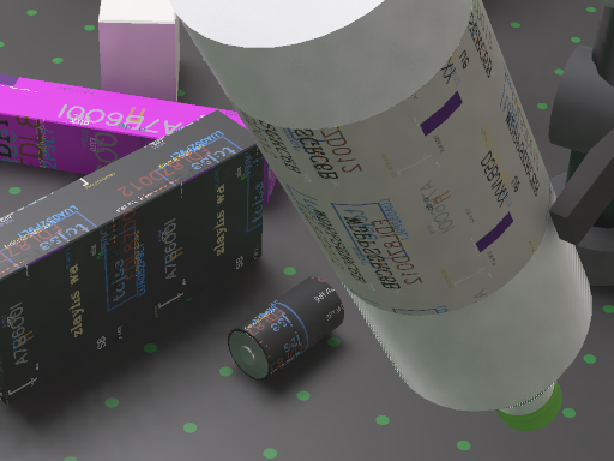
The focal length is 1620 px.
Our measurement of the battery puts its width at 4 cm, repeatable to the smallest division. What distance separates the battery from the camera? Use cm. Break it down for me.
Actual size = 4.0 cm, as given
Endpoints: (269, 304), (303, 351)
Size in pixels = √((303 - 269)² + (351 - 304)²) = 58 px
Distance from the camera = focal length × actual size / size in pixels = 1620 × 4.0 / 58 = 111.7 cm
